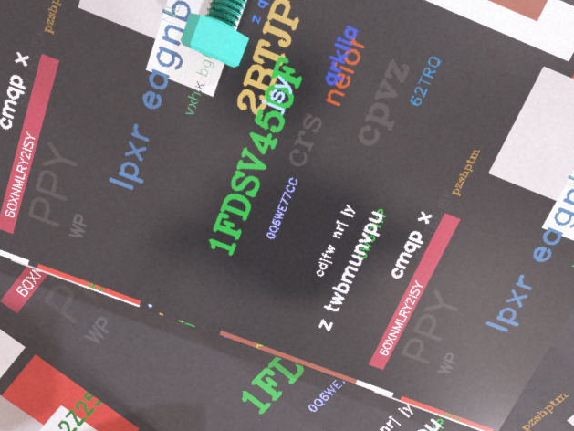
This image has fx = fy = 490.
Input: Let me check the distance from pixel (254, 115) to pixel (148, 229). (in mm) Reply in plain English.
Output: A string stretched from pixel (254, 115) to pixel (148, 229) would measure 41 millimeters.
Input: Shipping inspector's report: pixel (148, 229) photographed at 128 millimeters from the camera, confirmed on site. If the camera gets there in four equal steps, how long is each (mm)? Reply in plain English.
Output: It works out to 32 millimeters.
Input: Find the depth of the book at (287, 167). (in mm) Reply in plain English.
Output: Seen from the camera, the book at (287, 167) lies at a depth of 125 millimeters.
